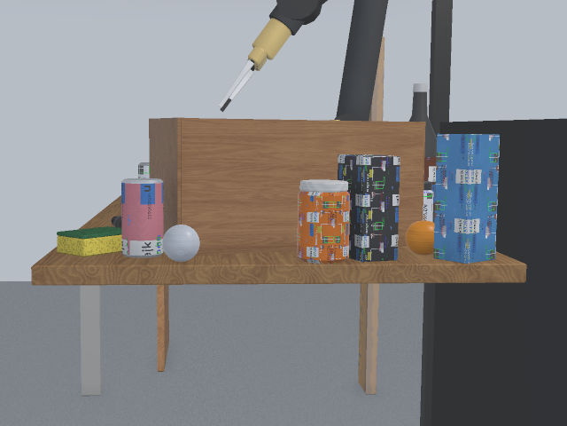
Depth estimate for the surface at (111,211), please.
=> Approximately 2.04 m
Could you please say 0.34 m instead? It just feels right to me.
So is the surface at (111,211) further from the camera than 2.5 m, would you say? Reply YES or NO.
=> NO
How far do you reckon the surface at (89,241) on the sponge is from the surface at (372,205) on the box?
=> Approximately 0.45 m
